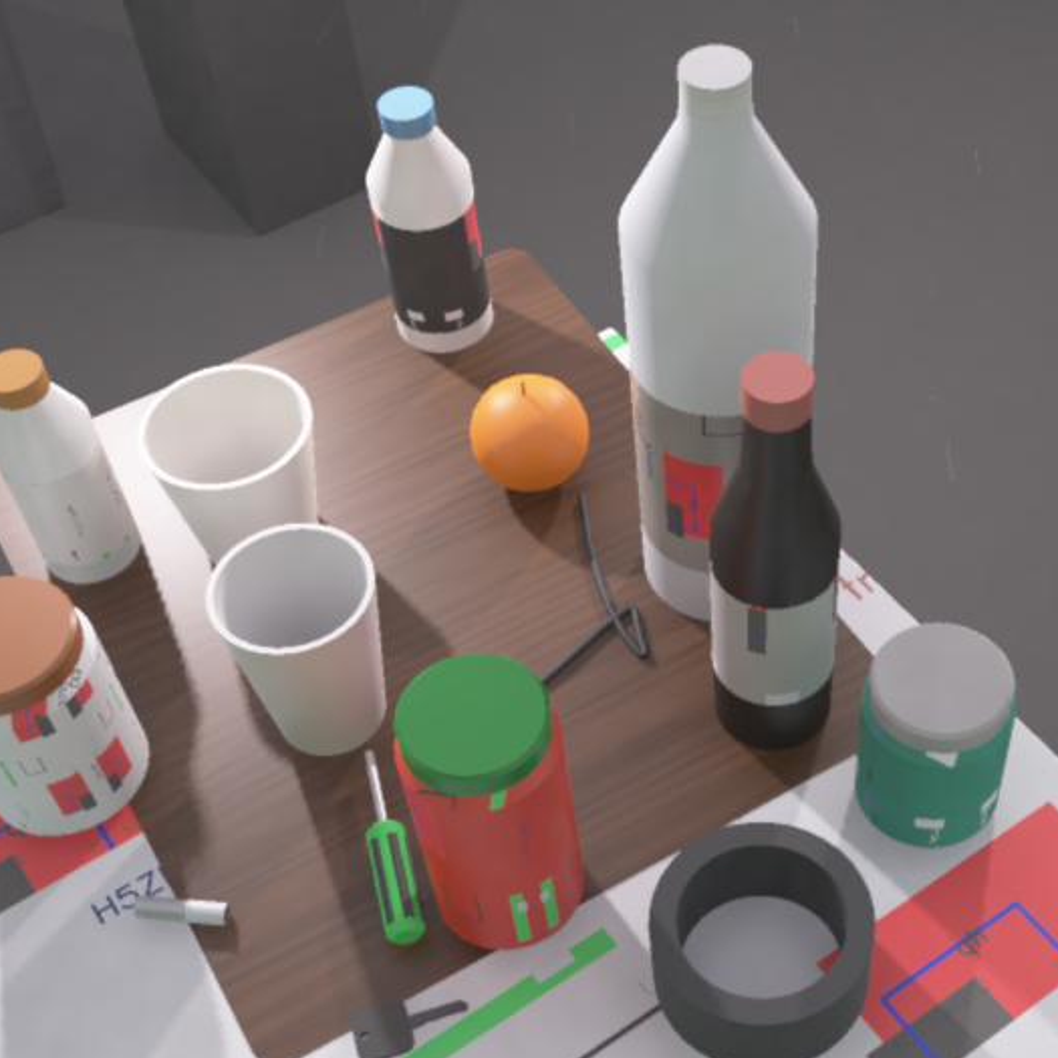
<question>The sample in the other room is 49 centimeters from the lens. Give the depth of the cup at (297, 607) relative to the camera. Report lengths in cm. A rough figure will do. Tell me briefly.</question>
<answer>About 88 centimeters.</answer>
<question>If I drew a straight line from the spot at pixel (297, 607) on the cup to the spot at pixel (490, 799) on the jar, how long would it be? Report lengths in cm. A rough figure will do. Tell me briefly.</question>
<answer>Somewhere around 22 centimeters.</answer>
